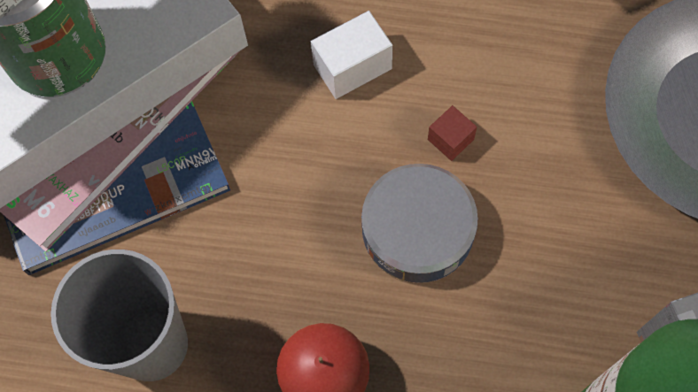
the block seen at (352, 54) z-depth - 766 millimetres
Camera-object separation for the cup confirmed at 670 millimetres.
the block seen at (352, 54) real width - 54 millimetres
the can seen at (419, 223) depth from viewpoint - 674 millimetres
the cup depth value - 670 millimetres
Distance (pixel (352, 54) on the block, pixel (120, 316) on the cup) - 242 millimetres
